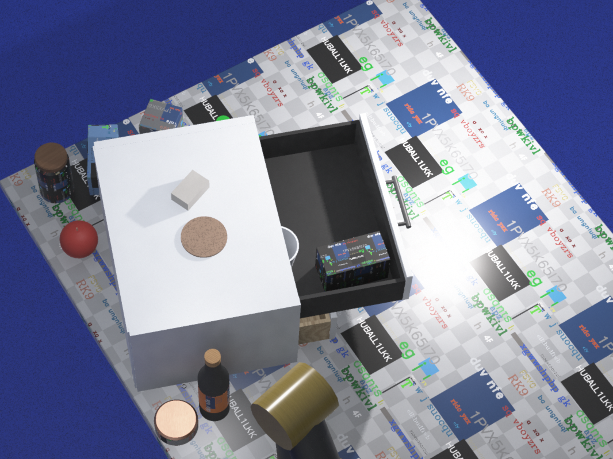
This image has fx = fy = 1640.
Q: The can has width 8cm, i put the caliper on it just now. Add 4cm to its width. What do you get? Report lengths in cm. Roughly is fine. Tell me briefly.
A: That would be 12cm.
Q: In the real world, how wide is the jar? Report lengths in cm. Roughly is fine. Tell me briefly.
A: 7cm
